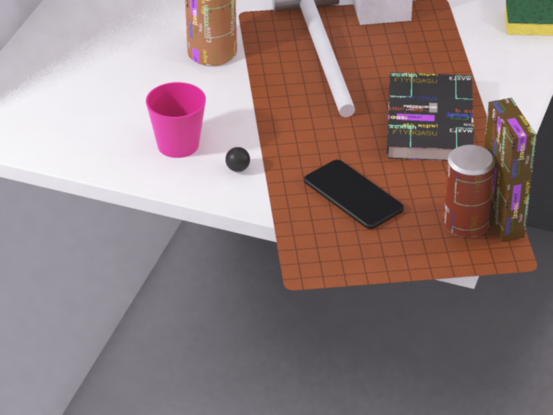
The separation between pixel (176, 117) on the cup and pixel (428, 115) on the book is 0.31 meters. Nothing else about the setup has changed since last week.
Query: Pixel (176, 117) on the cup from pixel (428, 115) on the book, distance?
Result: 0.31 meters
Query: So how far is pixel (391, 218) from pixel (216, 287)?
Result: 1.01 meters
